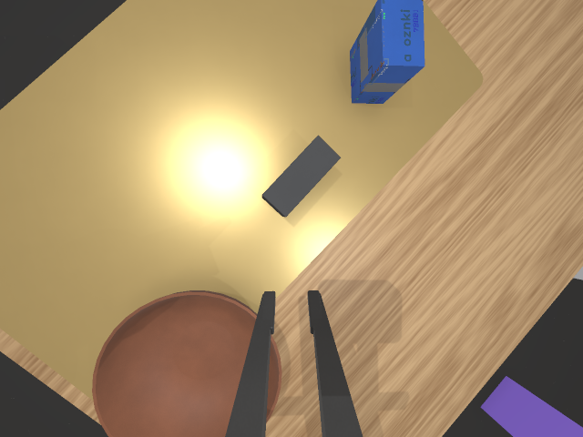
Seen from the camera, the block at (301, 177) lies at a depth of 24.2 centimetres.
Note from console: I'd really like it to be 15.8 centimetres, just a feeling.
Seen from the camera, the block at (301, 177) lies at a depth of 24.2 centimetres.
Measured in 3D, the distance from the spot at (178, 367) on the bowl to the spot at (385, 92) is 41.1 centimetres.
